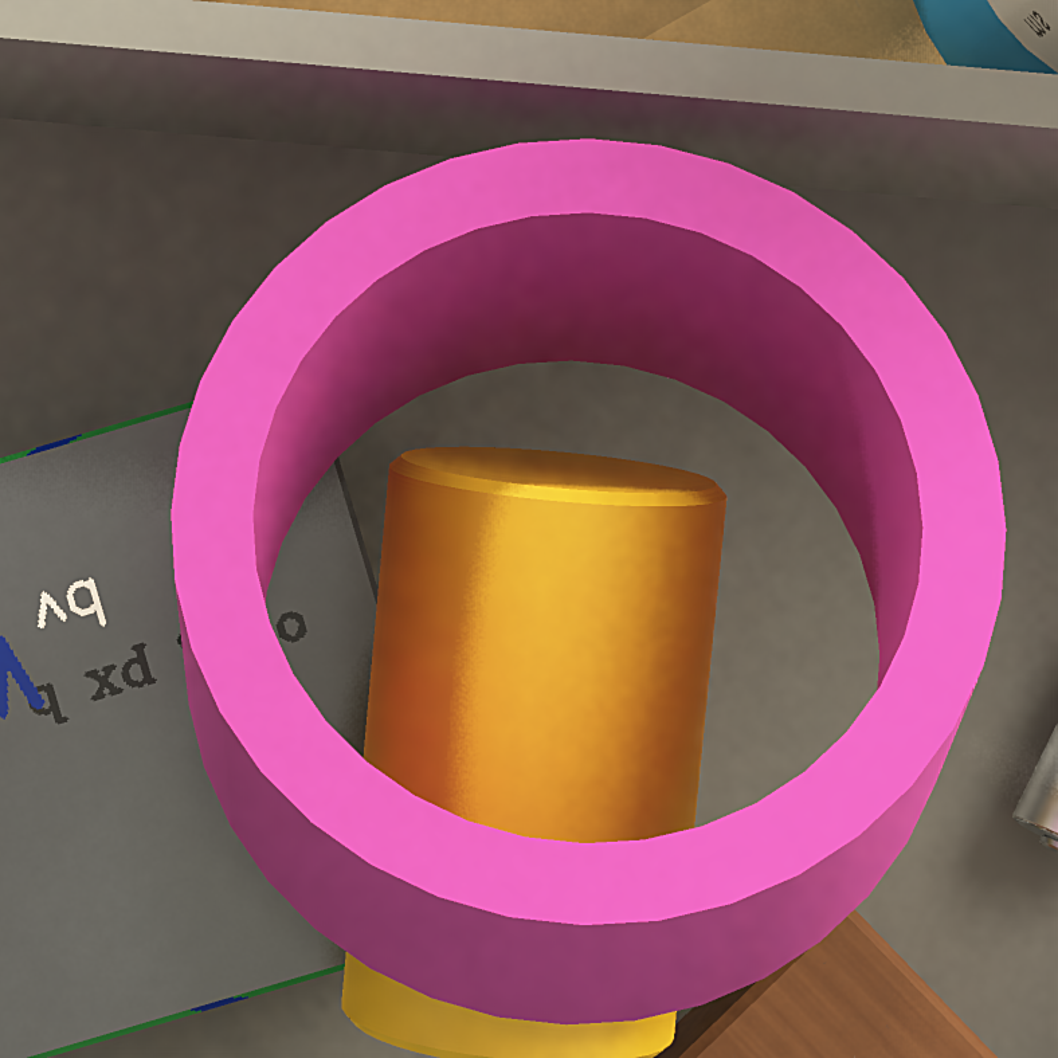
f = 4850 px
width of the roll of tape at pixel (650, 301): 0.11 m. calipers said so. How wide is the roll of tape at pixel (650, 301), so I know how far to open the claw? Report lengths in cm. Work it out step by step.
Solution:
Physical size ≈ 11.0 cm (from the question)
So the width is 11.0 cm.
